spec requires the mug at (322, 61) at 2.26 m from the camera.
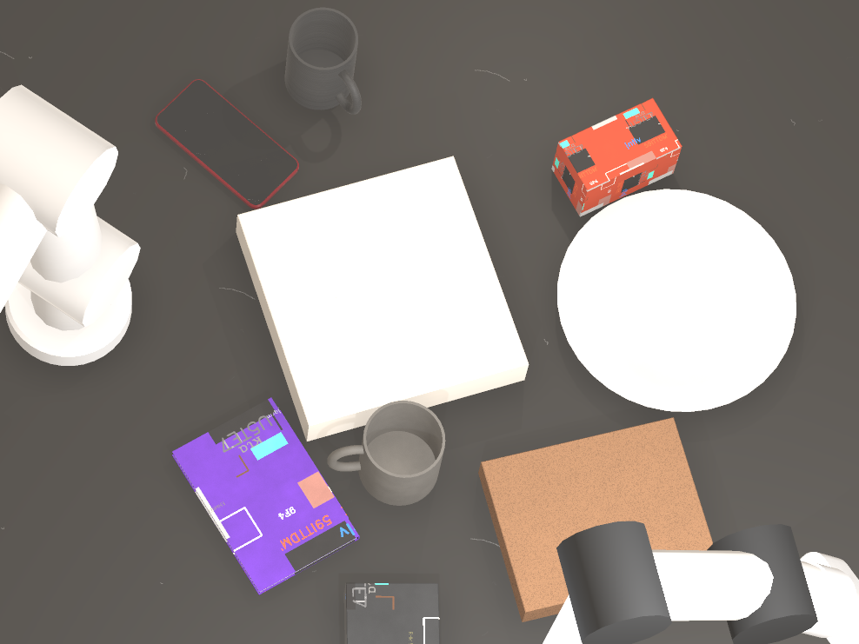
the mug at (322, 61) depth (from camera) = 4.52 m
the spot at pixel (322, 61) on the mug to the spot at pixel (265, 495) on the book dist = 0.52 m
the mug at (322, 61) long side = 0.12 m
